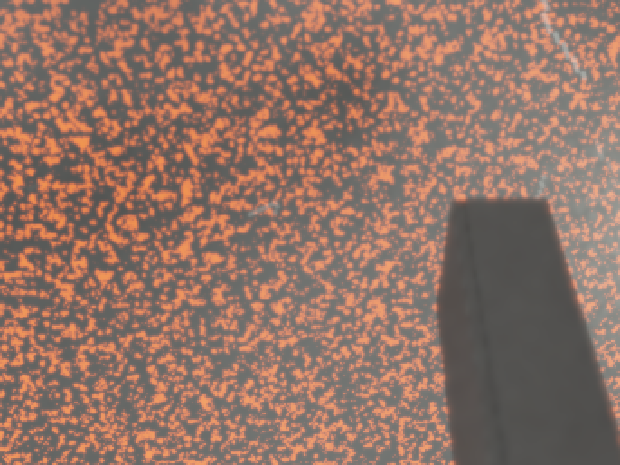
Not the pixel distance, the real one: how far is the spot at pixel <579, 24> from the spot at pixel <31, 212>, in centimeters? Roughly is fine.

I'd say 9 centimetres.

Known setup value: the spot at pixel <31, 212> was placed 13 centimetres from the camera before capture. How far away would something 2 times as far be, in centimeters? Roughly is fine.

It works out to 26 centimetres.

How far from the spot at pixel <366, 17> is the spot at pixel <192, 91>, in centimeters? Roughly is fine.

Straight line: 3 centimetres.

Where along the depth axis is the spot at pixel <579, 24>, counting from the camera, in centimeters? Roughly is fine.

13 centimetres from the camera.

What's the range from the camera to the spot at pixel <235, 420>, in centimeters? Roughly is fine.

15 centimetres.

